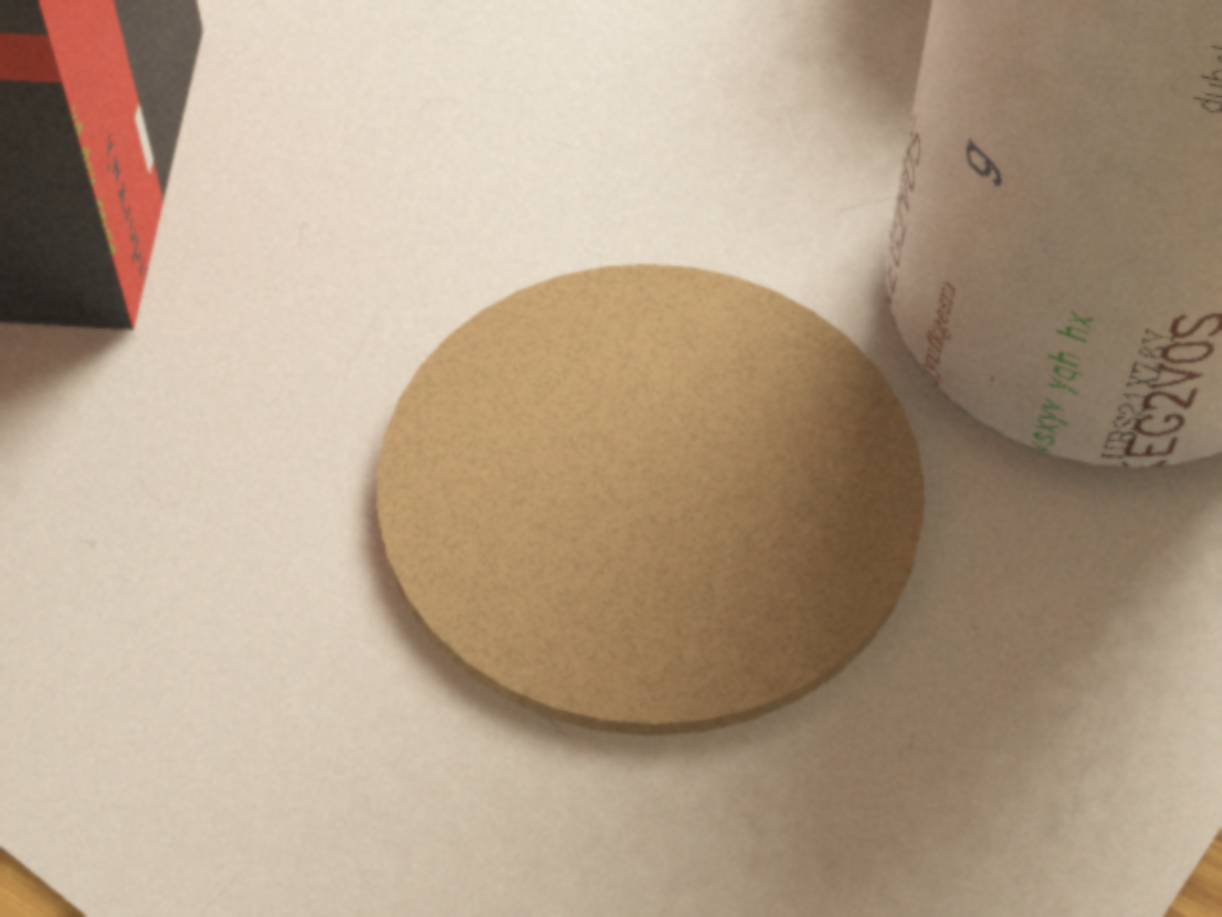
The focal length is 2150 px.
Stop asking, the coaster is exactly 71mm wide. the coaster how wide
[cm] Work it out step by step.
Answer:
Actual size ≈ 7.1 cm (from the question)
Answer: 7.1 cm
